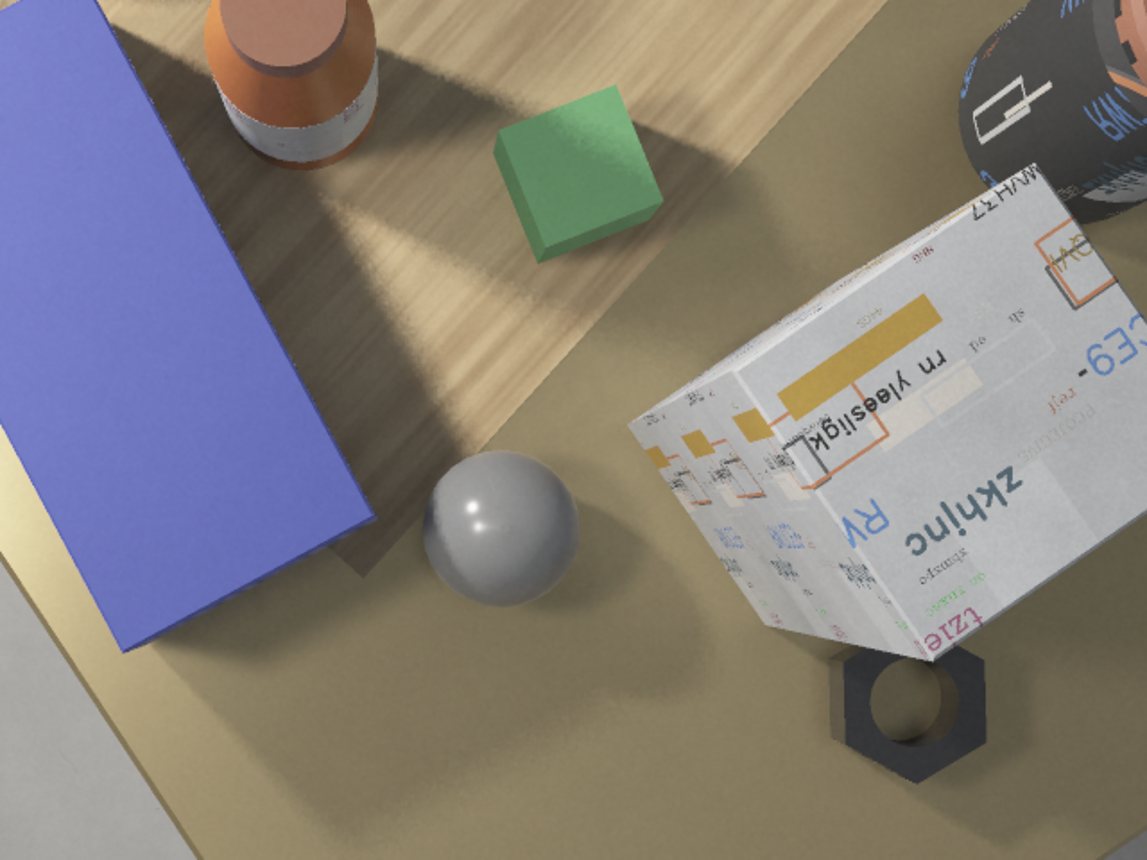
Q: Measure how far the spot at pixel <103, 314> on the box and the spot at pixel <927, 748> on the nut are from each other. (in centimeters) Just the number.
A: 25
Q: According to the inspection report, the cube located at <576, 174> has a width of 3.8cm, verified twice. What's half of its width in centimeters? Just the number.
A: 1.9
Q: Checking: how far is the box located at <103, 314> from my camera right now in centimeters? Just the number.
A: 56.2
